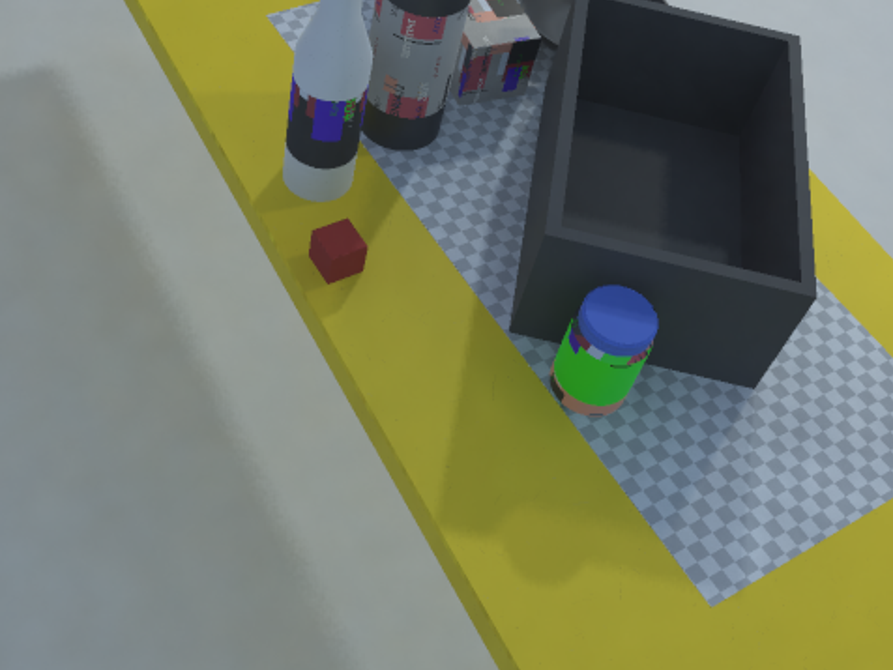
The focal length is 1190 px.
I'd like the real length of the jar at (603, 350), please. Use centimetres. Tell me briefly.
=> About 10cm.
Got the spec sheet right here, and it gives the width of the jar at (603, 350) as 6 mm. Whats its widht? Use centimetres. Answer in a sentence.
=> That 6 mm doesn't fit this picture. I'd estimate 6cm.
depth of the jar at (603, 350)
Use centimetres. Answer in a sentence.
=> Its depth is about 84cm.
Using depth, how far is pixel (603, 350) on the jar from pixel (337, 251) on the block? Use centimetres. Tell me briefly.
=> Somewhere around 22cm.
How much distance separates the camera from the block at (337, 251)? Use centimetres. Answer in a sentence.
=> It's about 93cm away.
